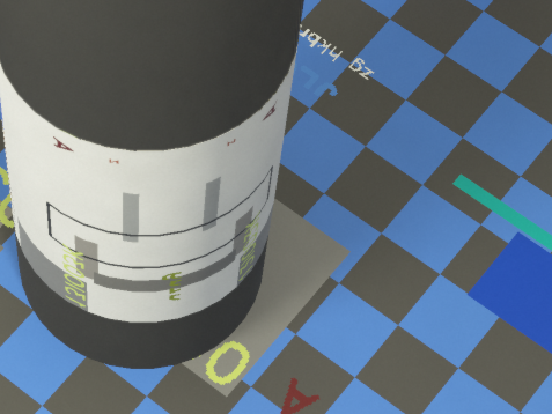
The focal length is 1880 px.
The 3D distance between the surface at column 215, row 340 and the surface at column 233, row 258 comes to 6 centimeters.
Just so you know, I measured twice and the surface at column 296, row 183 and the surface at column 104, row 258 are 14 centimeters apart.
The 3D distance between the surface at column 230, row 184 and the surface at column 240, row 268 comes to 7 centimeters.
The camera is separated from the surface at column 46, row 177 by 59 centimeters.
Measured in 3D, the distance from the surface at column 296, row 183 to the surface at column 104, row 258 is 14 centimeters.
